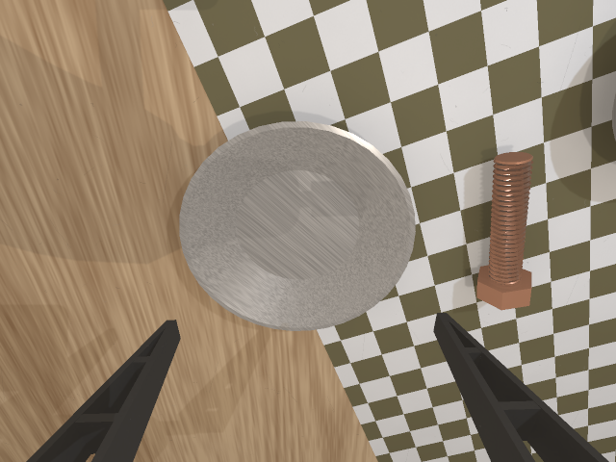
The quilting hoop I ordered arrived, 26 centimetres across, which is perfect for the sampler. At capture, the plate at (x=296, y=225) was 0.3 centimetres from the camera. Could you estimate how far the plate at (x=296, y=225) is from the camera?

It looks closer to 22.6 centimetres, so I'd double-check that 0.3 centimetres.

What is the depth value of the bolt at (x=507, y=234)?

20.8 centimetres.

